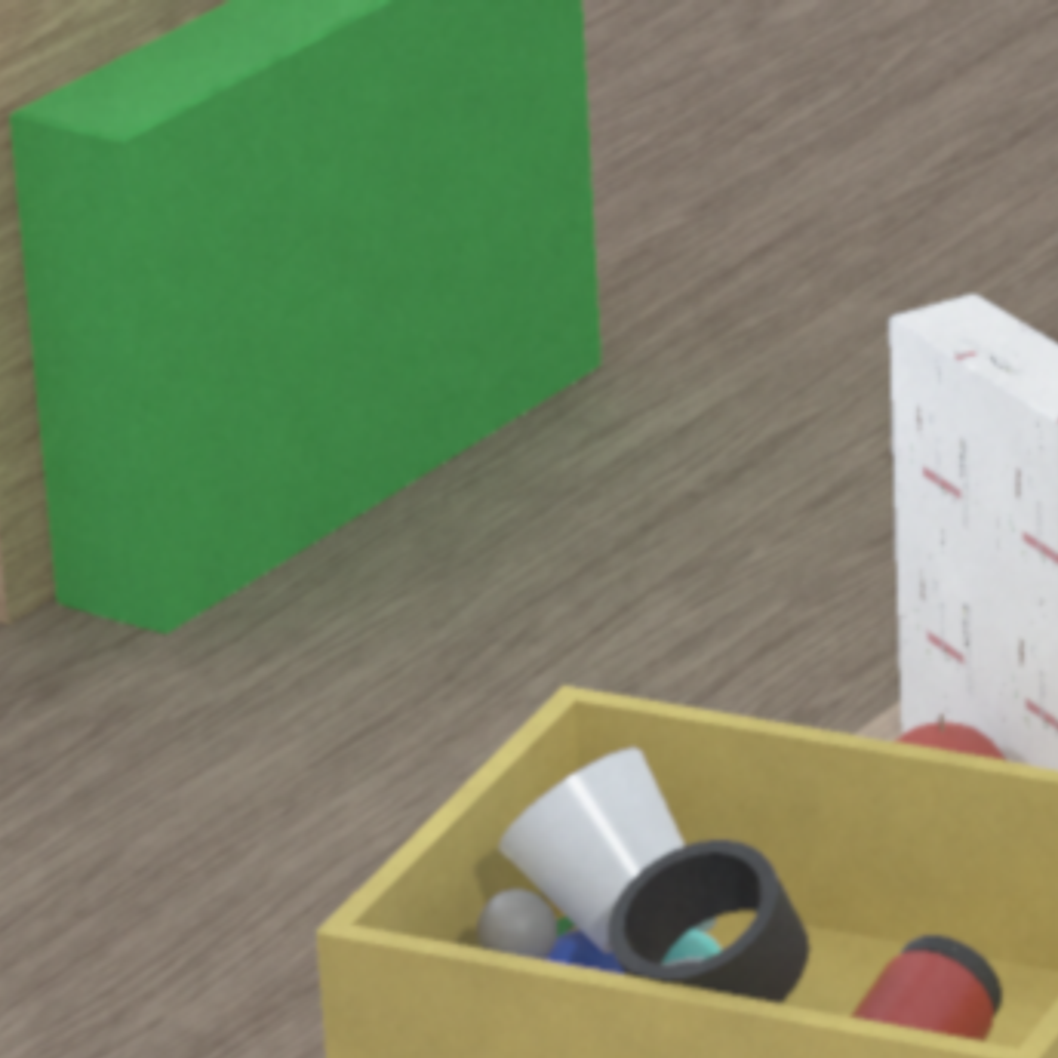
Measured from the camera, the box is 3.63 meters away.
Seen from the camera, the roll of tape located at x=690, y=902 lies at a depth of 3.41 meters.
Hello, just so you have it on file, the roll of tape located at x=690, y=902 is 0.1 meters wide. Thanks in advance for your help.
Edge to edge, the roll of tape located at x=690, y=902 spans 0.1 meters.
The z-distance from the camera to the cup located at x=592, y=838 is 3.41 meters.
